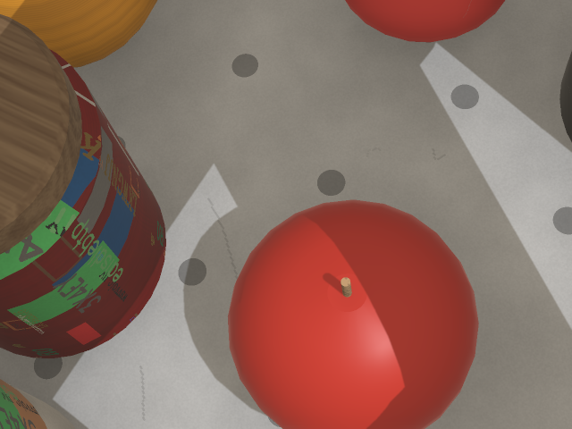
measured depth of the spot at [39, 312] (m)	0.28
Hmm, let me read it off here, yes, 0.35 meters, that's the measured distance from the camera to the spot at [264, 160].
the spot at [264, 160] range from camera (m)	0.35
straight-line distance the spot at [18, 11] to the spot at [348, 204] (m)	0.13
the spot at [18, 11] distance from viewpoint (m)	0.31
